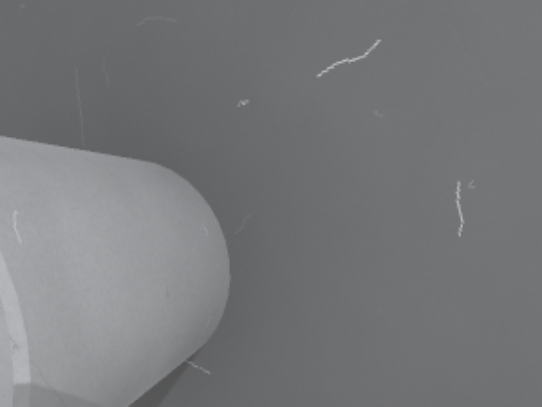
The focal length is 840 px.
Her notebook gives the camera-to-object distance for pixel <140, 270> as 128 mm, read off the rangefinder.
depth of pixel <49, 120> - 177 mm
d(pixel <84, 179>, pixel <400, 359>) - 63 mm
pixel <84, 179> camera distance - 129 mm
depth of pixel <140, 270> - 128 mm
